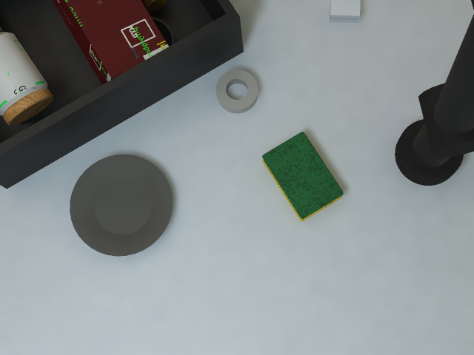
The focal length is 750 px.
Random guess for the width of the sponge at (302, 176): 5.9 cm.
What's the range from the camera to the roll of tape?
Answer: 108.2 cm
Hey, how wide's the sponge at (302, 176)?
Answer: 7.1 cm
